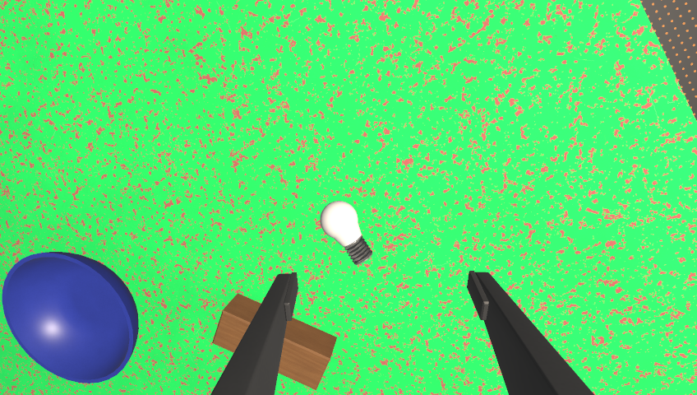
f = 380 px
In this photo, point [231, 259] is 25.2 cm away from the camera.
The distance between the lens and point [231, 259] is 25.2 cm.
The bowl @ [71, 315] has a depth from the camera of 28.2 cm.
